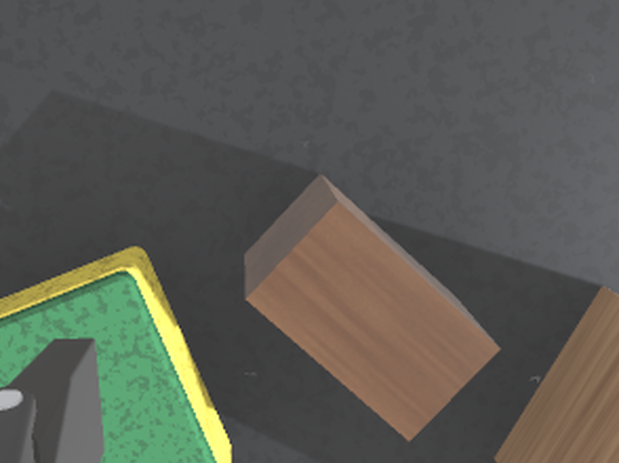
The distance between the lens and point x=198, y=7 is 7.5 in.
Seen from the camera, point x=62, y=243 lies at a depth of 7.9 in.
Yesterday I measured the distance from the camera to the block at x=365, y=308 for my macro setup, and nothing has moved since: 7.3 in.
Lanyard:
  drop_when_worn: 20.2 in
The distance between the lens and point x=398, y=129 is 8.5 in.
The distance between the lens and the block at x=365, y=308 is 7.3 in.
